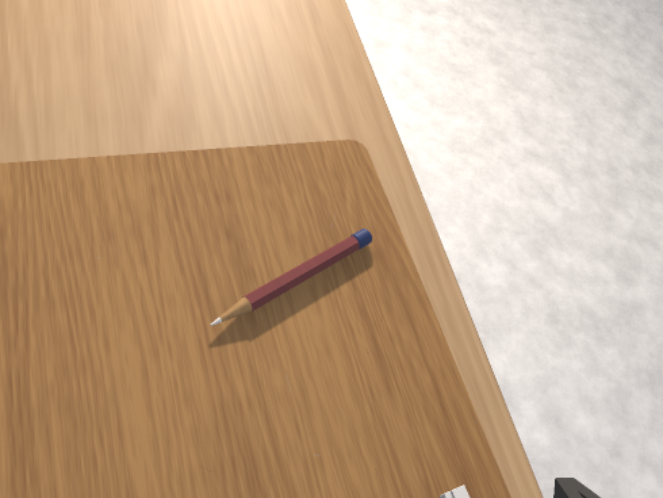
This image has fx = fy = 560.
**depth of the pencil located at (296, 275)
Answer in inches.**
~12.3 inches

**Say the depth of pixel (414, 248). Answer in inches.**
~13.8 inches

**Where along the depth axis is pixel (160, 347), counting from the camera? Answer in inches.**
~11.2 inches

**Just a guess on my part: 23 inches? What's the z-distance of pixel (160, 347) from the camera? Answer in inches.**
~11.2 inches

